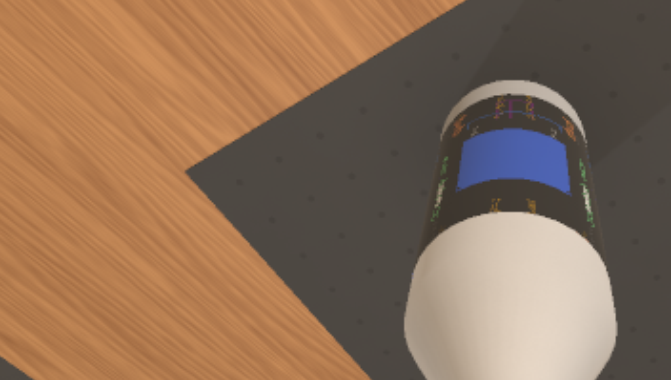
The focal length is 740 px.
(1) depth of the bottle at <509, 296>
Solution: 18.9cm
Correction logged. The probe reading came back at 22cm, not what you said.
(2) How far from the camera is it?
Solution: 22cm
